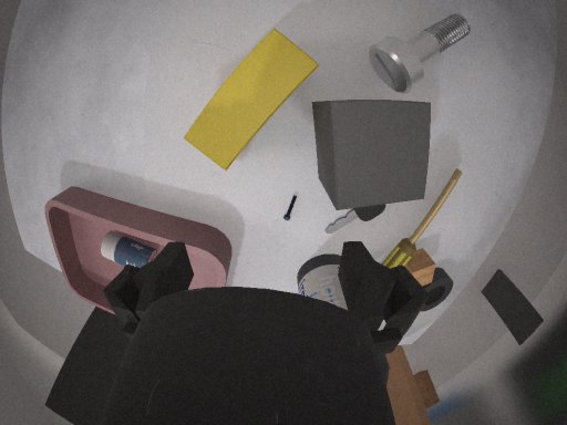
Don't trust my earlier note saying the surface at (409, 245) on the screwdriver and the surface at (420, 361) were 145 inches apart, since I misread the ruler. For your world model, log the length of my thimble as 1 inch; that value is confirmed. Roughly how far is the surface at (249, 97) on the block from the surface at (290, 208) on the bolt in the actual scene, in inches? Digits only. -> 4
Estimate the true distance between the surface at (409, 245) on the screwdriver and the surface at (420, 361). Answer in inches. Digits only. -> 110
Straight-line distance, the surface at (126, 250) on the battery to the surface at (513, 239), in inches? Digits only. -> 85
